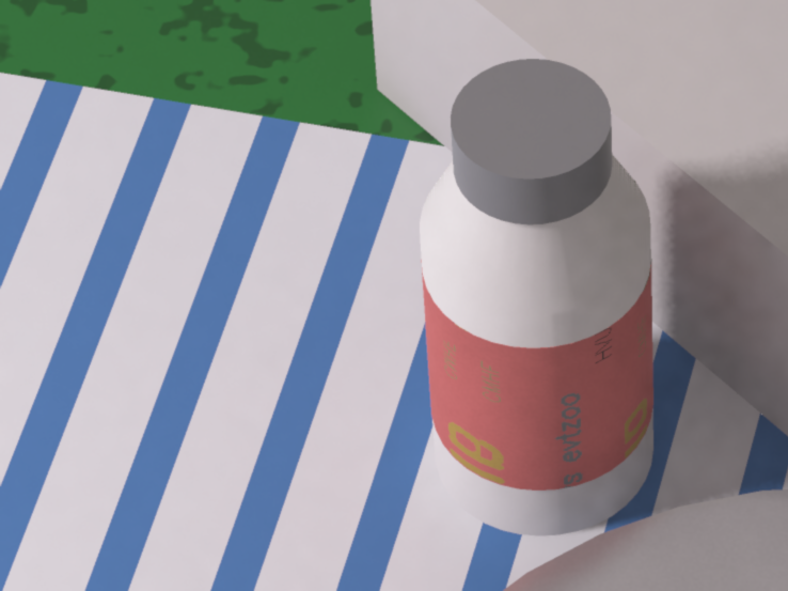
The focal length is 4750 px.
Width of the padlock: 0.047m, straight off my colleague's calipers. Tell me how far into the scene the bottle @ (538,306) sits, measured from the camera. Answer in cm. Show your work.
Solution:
Actual span ≈ 4.4 cm
Edge pixels: (424, 300), (652, 294)
Span in the image = sqrt((652 - 424)^2 + (300 - 294)^2) = 228 px
Distance from the camera = focal length * actual span / span in the image = 4750 * 4.4 / 228 = 91.7 cm
